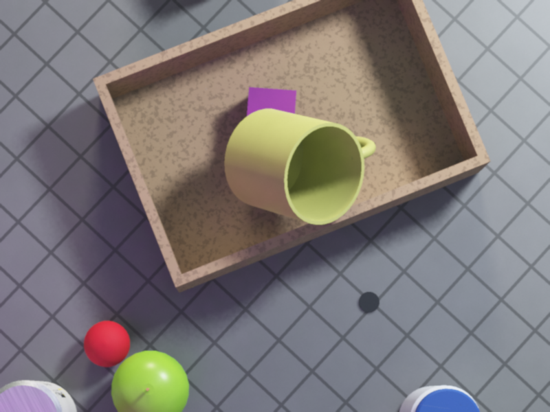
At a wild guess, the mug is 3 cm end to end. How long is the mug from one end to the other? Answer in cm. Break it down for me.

Distance ≈ 141.8 cm
Endpoints: (227, 144), (361, 185)
Size in pixels = √((361 - 227)² + (185 - 144)²) = 140 px
Focal length ≈ 1630 px
True size = distance × size in pixels / focal length = 141.8 × 140 / 1630 = 12.2 cm
